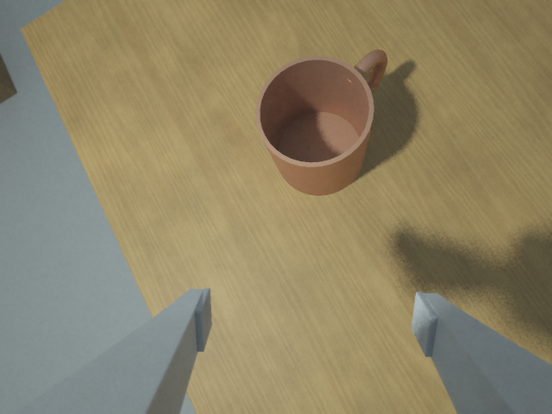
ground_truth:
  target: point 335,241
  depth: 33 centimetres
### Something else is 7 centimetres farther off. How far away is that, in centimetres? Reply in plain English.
That would be 40 centimetres.

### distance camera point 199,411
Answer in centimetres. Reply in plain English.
The range from the camera to point 199,411 is 32.2 centimetres.

